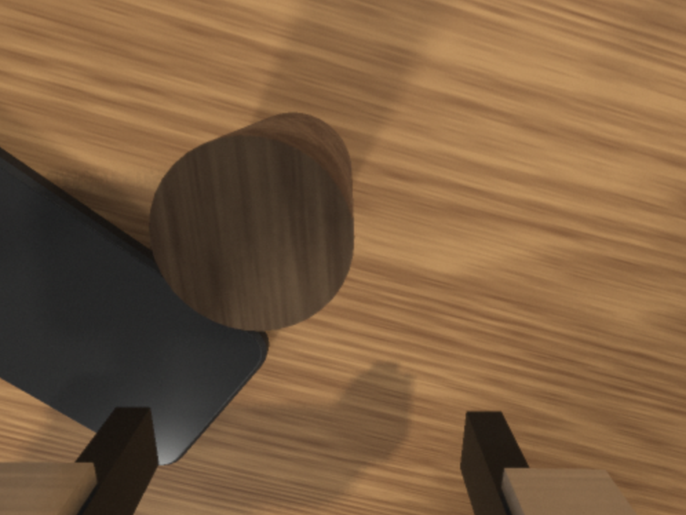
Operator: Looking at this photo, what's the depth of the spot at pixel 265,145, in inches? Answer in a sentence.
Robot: The spot at pixel 265,145 has a depth from the camera of 2.9 inches.
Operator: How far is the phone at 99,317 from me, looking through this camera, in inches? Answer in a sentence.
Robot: The phone at 99,317 has a depth from the camera of 6.1 inches.
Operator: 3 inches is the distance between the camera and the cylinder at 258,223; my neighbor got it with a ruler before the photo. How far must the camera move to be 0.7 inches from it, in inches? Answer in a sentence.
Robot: Going by the figure you gave, it's 2.3 inches.
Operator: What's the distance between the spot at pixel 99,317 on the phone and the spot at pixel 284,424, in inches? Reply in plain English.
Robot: Straight-line distance, the spot at pixel 99,317 on the phone to the spot at pixel 284,424: 3 inches.
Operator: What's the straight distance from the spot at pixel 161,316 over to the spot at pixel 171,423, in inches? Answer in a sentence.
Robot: The distance from the spot at pixel 161,316 to the spot at pixel 171,423 is 1.7 inches.
